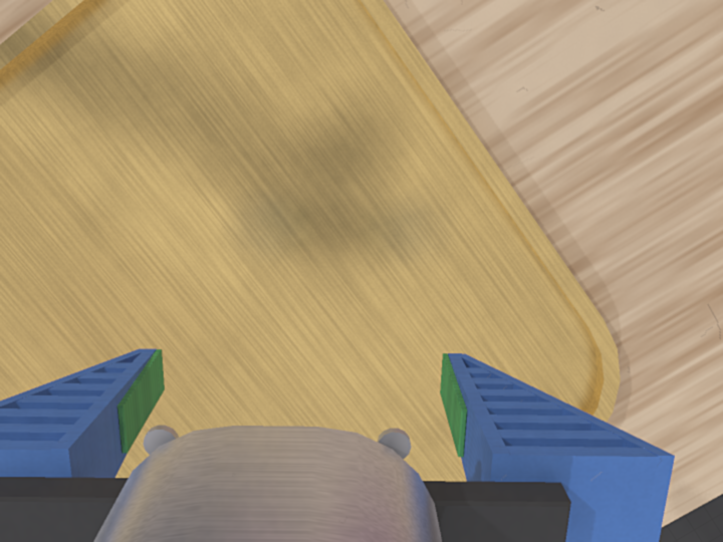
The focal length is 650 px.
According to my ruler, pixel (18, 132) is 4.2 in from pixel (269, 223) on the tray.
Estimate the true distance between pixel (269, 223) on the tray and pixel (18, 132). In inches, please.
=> 4.2 in
